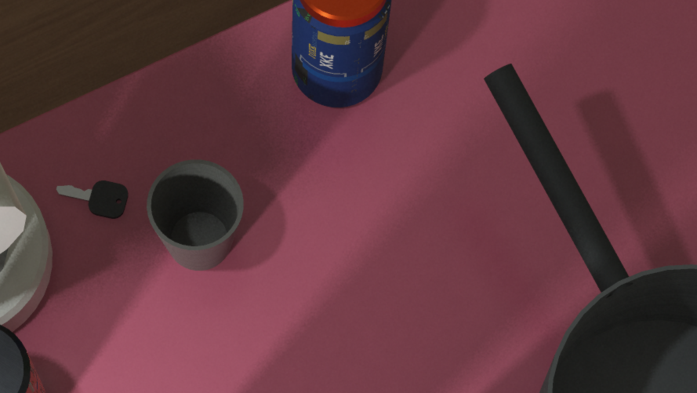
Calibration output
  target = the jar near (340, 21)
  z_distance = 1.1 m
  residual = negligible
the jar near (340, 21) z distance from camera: 1.1 m
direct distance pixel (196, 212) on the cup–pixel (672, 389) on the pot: 0.3 m
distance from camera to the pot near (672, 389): 1.2 m
